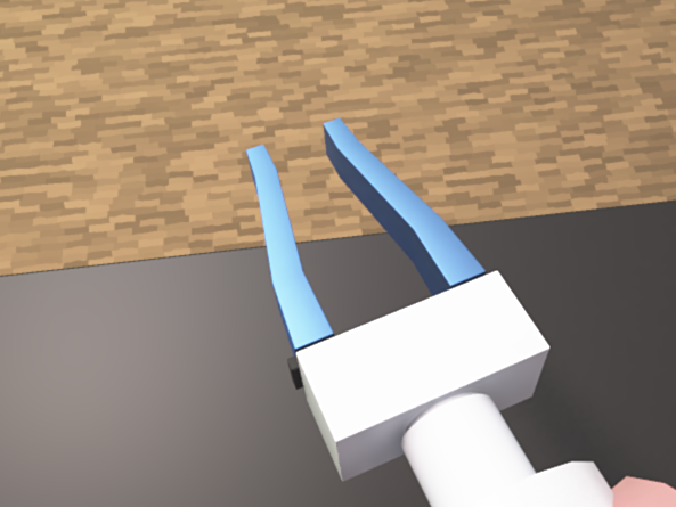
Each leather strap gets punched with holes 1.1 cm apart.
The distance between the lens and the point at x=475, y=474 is 26.2 cm.
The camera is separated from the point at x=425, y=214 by 34 cm.
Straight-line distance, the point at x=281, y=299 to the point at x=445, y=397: 8.3 cm.
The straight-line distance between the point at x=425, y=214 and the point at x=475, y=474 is 12.4 cm.
